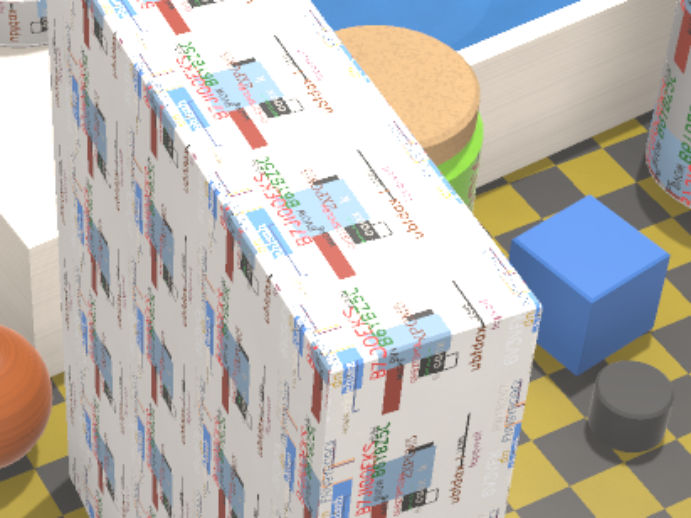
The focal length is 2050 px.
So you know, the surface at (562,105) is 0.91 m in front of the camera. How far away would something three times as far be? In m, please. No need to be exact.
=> It works out to 2.73 m.
